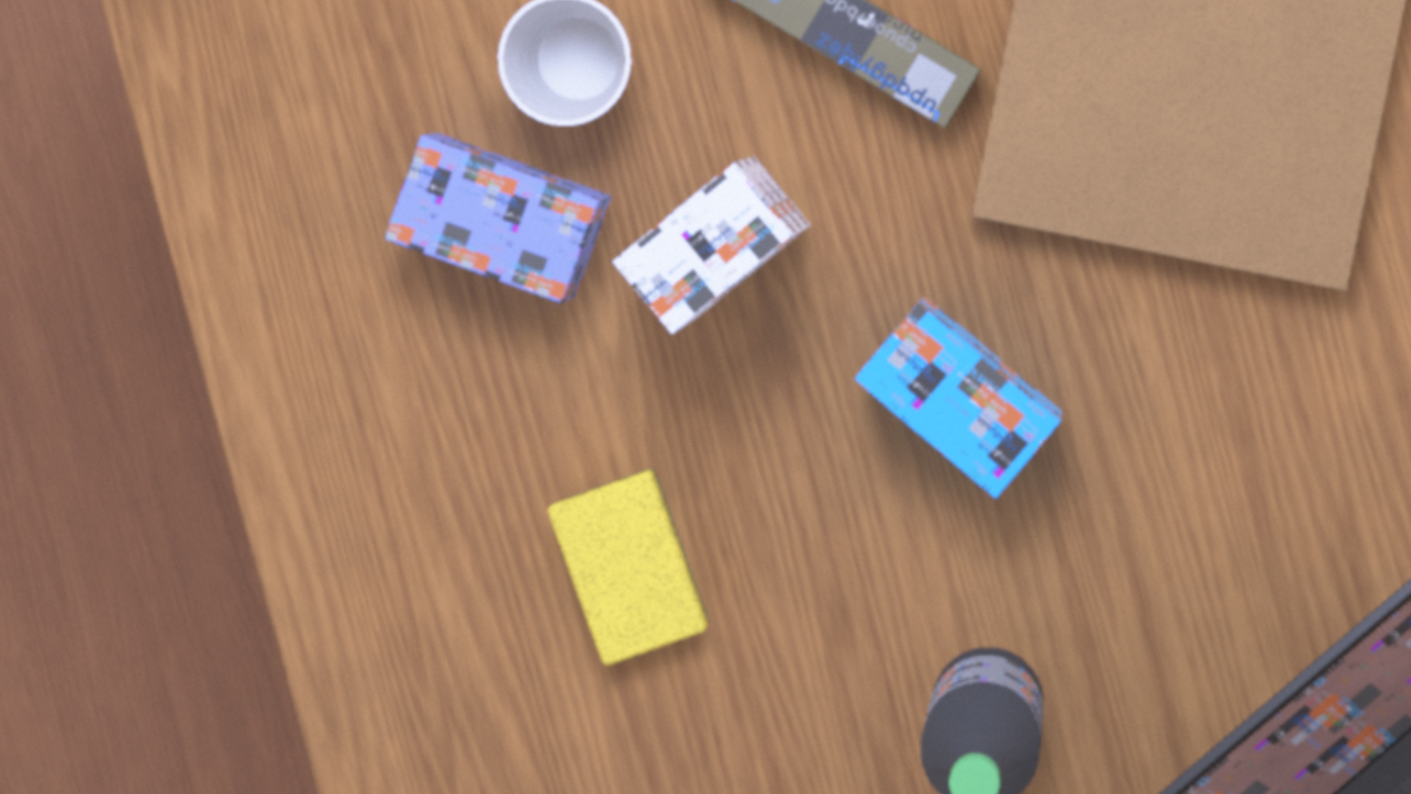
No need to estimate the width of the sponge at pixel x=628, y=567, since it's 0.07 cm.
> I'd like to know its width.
It looks closer to 0.07m, so I'd double-check that 0.07 cm.
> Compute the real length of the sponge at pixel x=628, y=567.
0.11m
